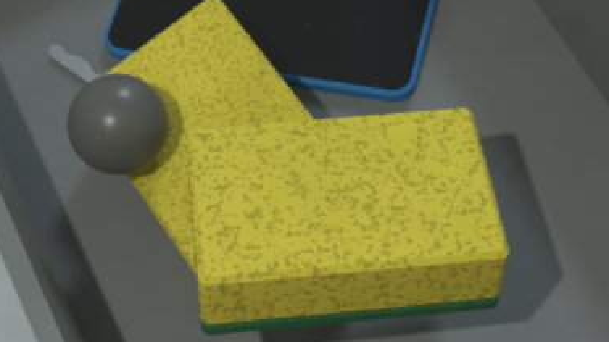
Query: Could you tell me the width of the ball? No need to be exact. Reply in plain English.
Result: I'd put it at 4 cm.
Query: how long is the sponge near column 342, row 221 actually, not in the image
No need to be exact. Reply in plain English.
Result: Probably 11 cm.
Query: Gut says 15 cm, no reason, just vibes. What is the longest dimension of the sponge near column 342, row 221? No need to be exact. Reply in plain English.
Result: It measures roughly 11 cm.
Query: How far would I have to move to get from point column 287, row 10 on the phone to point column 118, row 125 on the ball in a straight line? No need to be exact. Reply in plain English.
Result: About 13 cm.
